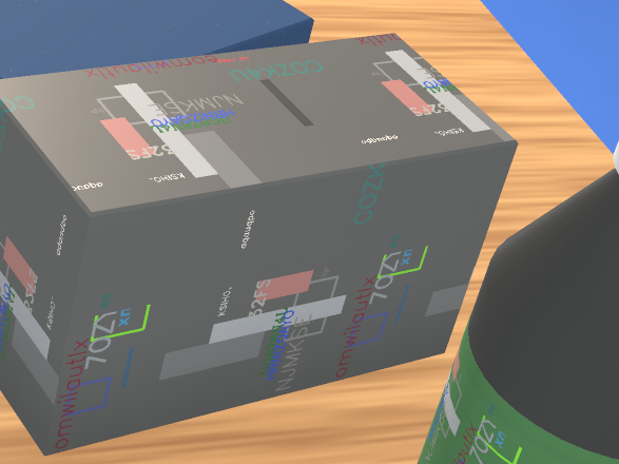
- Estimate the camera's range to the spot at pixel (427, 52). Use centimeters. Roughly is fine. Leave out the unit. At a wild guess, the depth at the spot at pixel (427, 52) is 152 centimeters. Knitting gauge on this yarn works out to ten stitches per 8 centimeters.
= 67
